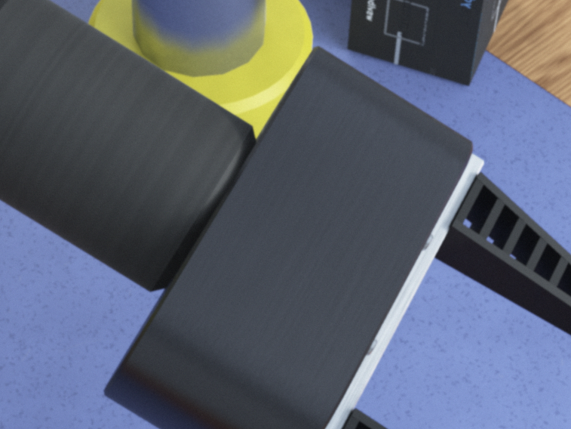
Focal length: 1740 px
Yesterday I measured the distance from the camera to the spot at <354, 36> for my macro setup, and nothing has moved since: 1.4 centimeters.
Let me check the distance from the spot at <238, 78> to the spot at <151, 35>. 4.6 centimeters
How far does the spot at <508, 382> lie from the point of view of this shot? 76.4 centimeters
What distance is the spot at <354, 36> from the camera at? That 1.4 centimeters doesn't fit this picture. I'd estimate 88.1 centimeters.
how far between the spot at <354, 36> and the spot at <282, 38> 5.1 centimeters
